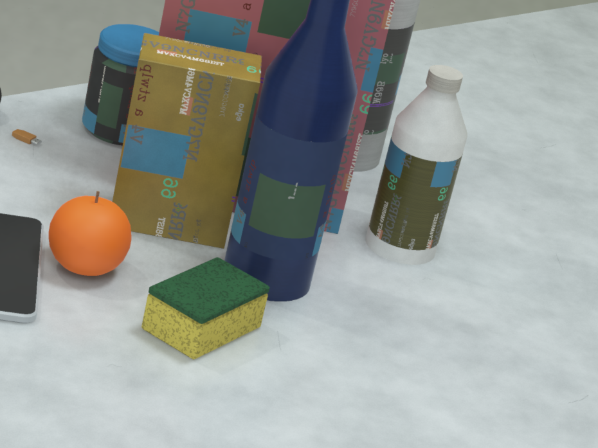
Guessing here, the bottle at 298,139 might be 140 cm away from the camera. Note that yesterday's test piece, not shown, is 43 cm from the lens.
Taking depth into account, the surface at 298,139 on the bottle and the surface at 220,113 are 10 cm apart.
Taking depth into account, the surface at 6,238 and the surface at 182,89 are 19 cm apart.
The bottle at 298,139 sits 161 cm from the camera.
